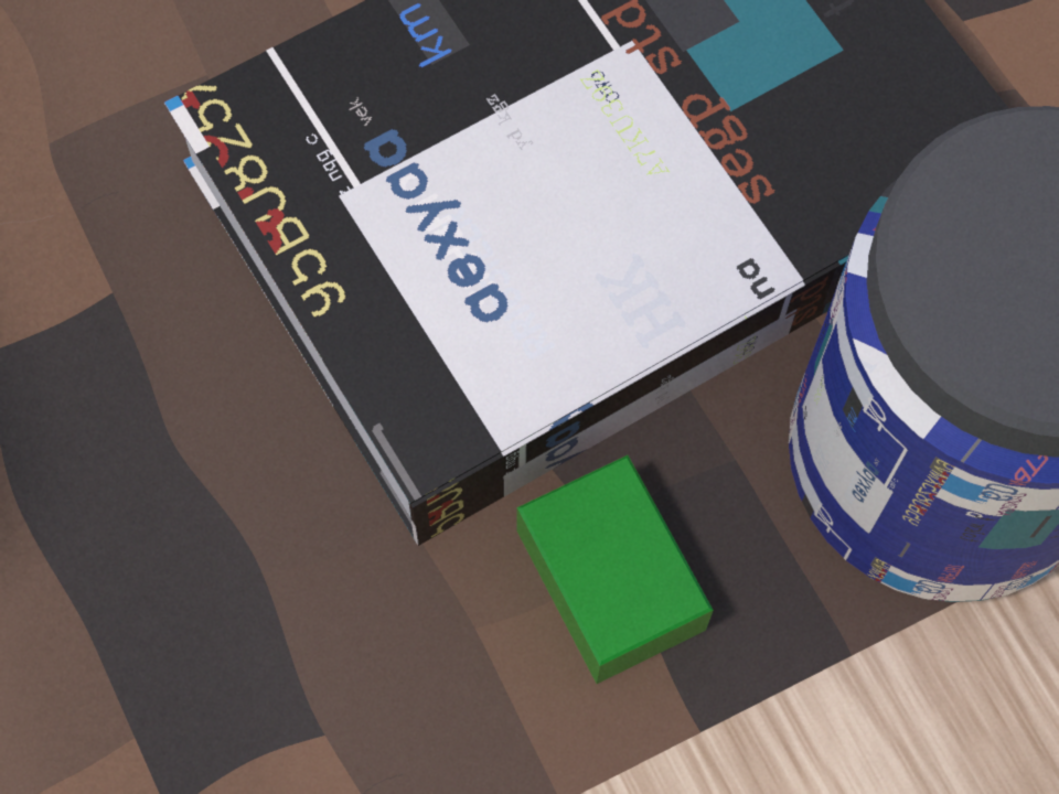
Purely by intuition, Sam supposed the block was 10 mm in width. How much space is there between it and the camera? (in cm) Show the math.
Physical size ≈ 3.2 cm
Endpoints: (553, 599), (672, 536)
Size in the image = √((672 - 553)² + (599 - 536)²) = 135 px
Focal length ≈ 1990 px
Distance from the camera = focal length · physical size / size in the image = 1990 · 3.2 / 135 = 47.2 cm
